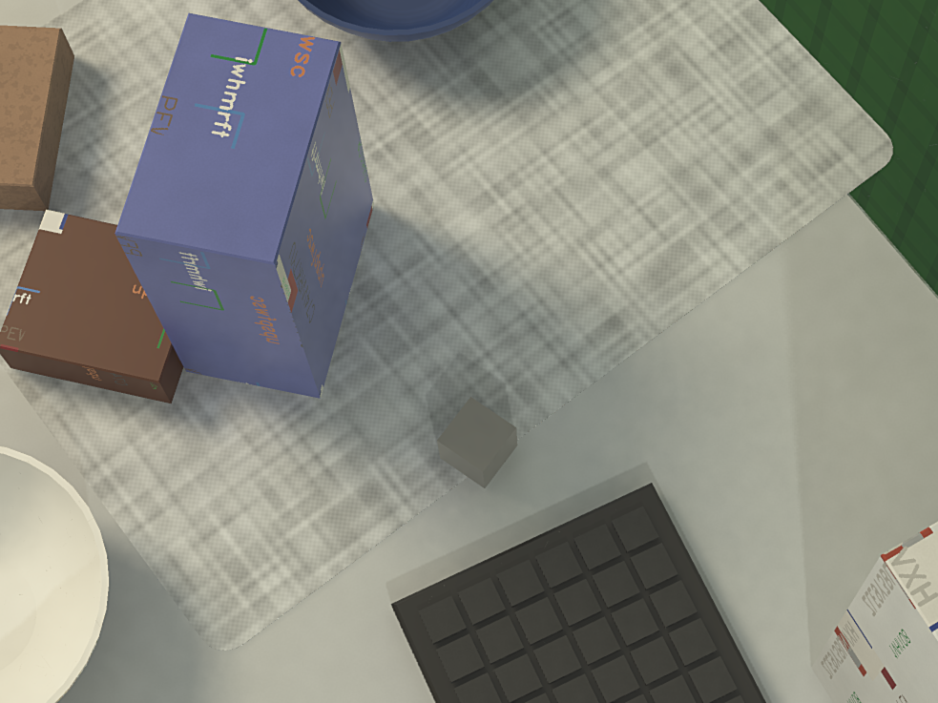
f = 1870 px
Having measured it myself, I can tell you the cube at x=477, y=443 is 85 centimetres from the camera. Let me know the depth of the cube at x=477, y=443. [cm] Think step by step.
Distance ≈ 85.0 cm (your figure)
So the depth is 85.0 cm.
